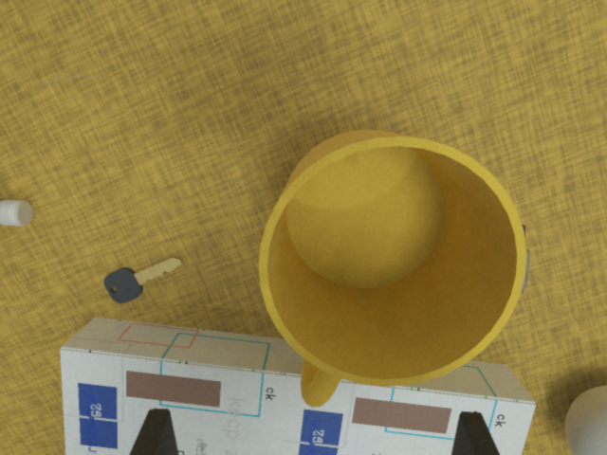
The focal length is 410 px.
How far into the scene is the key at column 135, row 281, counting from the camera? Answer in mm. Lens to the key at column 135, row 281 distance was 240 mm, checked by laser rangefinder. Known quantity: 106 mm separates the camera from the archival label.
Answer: 240 mm
